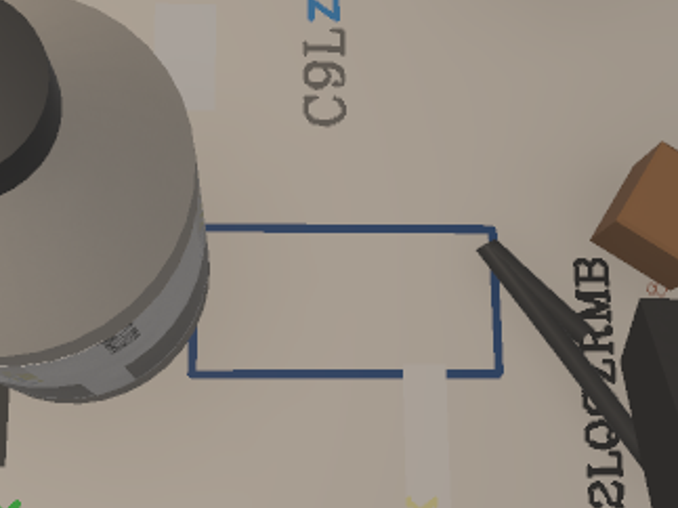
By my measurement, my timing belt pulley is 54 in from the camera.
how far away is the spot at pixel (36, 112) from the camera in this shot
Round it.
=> approximately 7 in
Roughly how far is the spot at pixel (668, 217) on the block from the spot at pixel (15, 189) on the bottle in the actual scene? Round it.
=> approximately 7 in
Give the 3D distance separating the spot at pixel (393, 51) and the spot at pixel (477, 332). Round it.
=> approximately 3 in
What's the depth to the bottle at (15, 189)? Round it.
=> approximately 7 in
